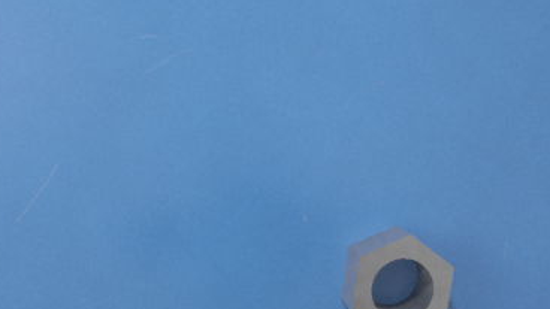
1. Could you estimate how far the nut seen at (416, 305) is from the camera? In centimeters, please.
The distance from the camera to the nut seen at (416, 305) is 20.2 centimeters.
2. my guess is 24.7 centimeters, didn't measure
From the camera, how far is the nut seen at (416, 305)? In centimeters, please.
The z-distance from the camera to the nut seen at (416, 305) is 20.2 centimeters.
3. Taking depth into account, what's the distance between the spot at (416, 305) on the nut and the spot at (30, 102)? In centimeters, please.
Measured in 3D, the distance from the spot at (416, 305) on the nut to the spot at (30, 102) is 14.5 centimeters.
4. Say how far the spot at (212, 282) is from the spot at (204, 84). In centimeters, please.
Measured point to point, the spot at (212, 282) and the spot at (204, 84) are 6.8 centimeters apart.
